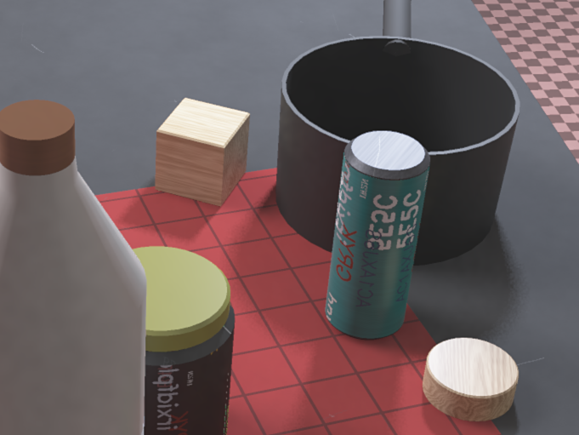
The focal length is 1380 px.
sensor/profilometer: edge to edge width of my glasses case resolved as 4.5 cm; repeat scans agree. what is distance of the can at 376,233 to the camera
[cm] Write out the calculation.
Real size ≈ 5.2 cm
Edge pixels: (335, 228), (417, 242)
Size in the image = √((417 - 335)² + (242 - 228)²) = 83 px
Distance from the camera = focal length × real size / size in the image = 1380 × 5.2 / 83 = 86.5 cm
